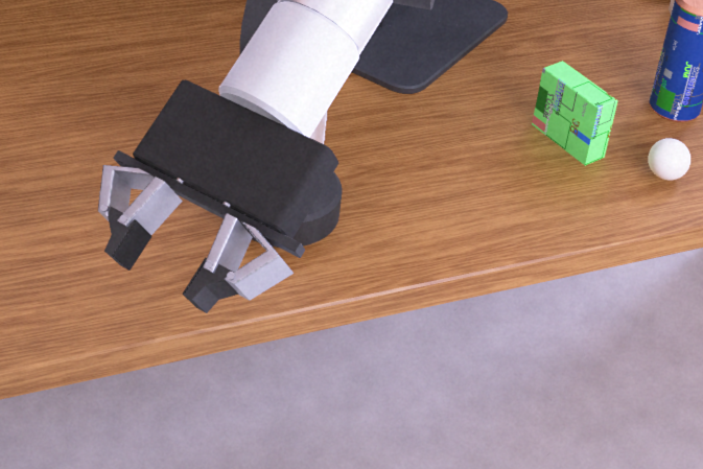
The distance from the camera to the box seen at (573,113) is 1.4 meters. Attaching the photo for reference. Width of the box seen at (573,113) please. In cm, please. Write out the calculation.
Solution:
Distance ≈ 140.0 cm, as given
Edges: (539, 88), (608, 137)
Size in the image = √((608 − 539)² + (137 − 88)²) = 85 px
Focal length ≈ 1430 px
True size = distance × size in the image / focal length = 140.0 × 85 / 1430 = 8.3 cm
